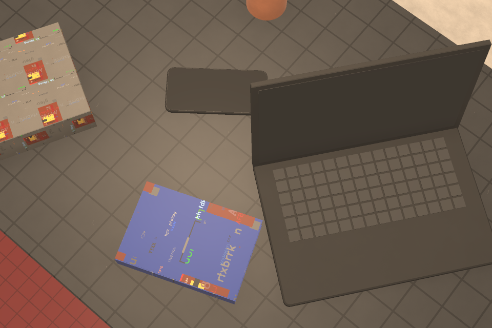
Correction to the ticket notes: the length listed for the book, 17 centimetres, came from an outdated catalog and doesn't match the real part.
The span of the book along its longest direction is 18 centimetres.
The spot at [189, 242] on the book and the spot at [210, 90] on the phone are 24 centimetres apart.
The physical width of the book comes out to 12 centimetres.
